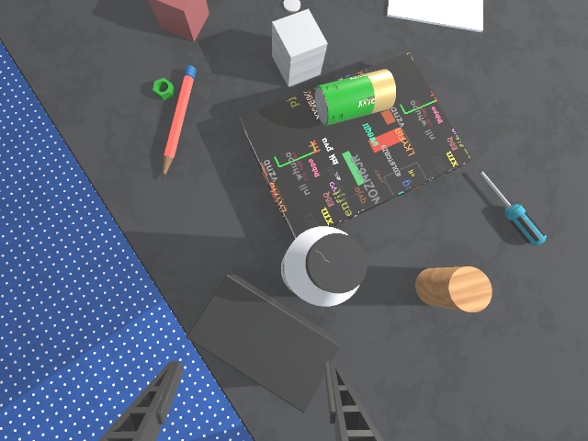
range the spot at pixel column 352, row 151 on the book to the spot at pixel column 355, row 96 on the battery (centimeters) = 4.6
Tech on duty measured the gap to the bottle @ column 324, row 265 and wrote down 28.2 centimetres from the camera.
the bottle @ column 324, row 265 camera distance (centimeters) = 28.2
